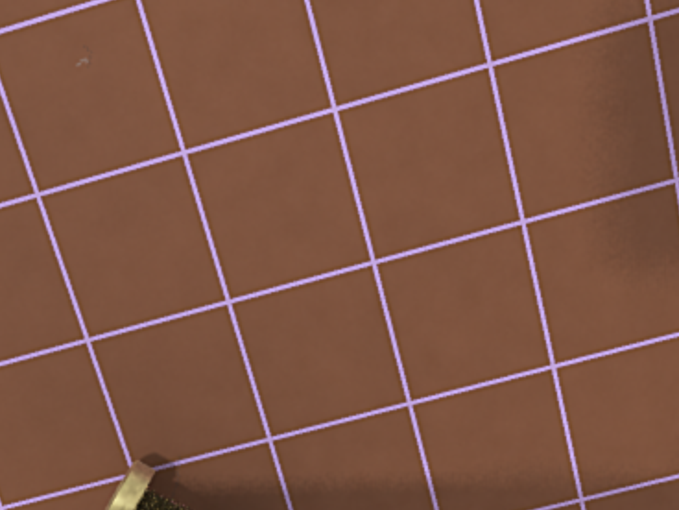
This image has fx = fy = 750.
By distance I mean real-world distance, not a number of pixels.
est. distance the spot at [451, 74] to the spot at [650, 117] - 1.3 inches.
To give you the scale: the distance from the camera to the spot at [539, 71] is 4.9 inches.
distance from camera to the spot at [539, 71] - 4.9 inches.
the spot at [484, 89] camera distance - 4.9 inches.
